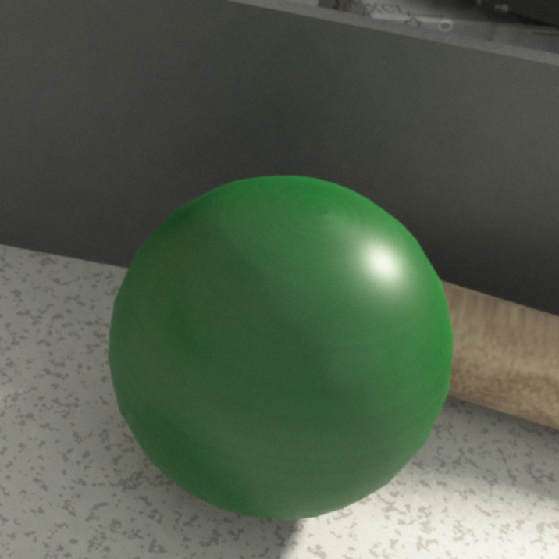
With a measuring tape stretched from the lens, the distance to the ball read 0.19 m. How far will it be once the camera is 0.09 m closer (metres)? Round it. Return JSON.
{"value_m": 0.1}
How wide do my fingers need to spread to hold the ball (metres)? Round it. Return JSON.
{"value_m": 0.06}
